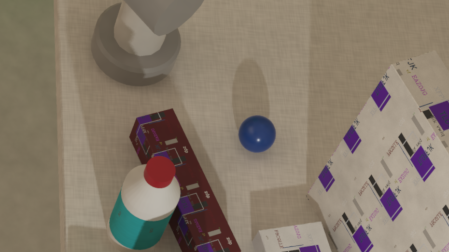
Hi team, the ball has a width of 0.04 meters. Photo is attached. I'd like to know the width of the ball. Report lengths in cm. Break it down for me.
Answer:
Physical size ≈ 4.0 cm (your figure)
So the width is 4.0 cm.
